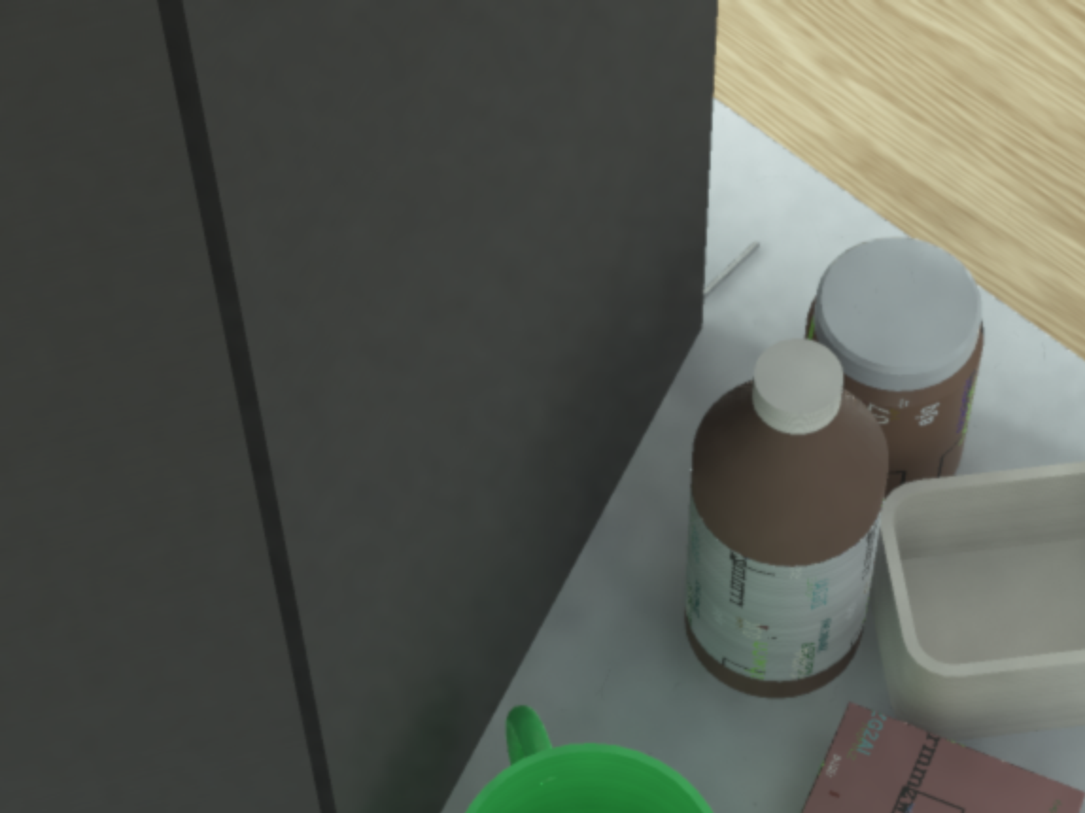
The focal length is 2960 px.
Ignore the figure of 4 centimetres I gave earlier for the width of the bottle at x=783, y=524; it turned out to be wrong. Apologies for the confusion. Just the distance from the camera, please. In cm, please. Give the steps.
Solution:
Actual size ~ 6.7 cm
Endpoints: (690, 513), (879, 524)
Apparent size = sqrt((879 - 690)**2 + (524 - 513)**2) = 189 px
Depth = focal length * actual size / apparent size = 2960 * 6.7 / 189 = 104.9 cm
